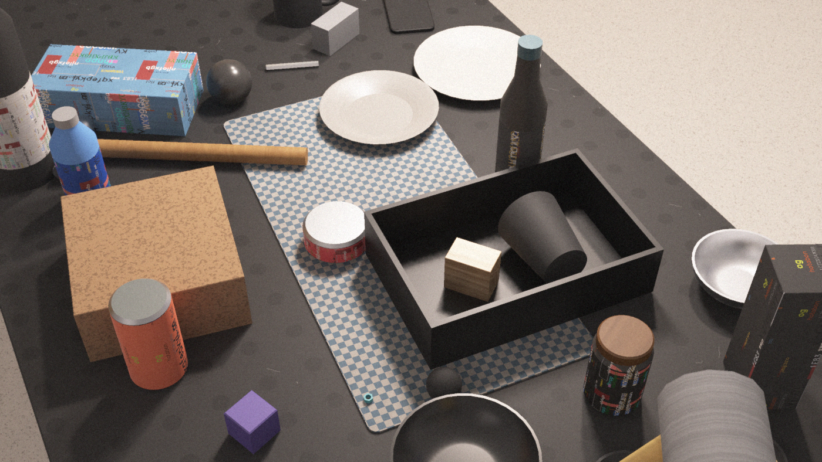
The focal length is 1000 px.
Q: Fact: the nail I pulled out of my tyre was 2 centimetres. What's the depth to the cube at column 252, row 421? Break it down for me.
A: Real span ≈ 5.4 cm
Endpoints: (234, 437), (271, 405)
Apparent span = sqrt((271 - 234)^2 + (437 - 405)^2) = 49 px
Distance = focal length * real span / apparent span = 1000 * 5.4 / 49 = 110.2 cm
